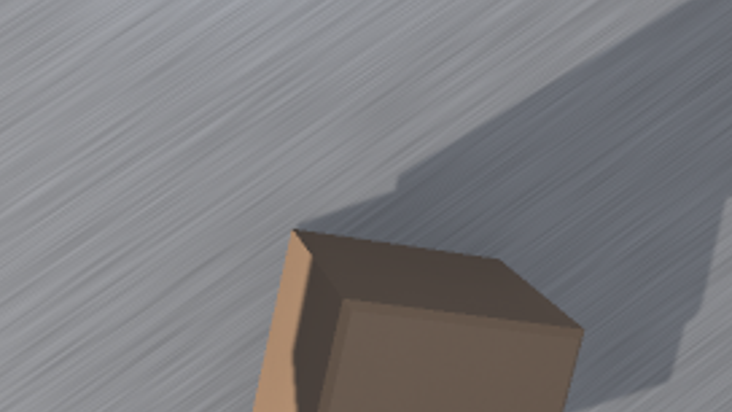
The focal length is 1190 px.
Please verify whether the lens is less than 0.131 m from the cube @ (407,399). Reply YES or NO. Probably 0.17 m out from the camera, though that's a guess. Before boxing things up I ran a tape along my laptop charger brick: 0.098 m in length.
NO
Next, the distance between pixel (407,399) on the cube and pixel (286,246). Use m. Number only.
0.039
